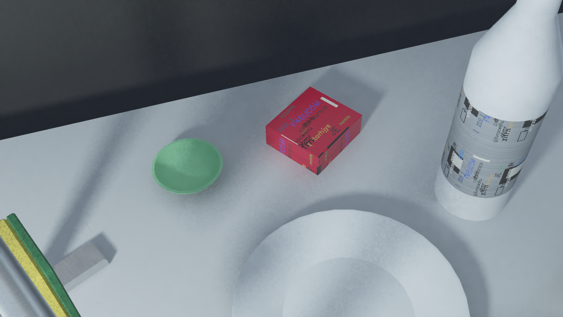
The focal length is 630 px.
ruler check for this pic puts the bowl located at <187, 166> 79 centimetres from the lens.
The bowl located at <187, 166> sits 79 centimetres from the camera.
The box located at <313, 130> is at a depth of 78.4 centimetres.
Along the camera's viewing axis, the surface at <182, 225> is 73.8 centimetres out.
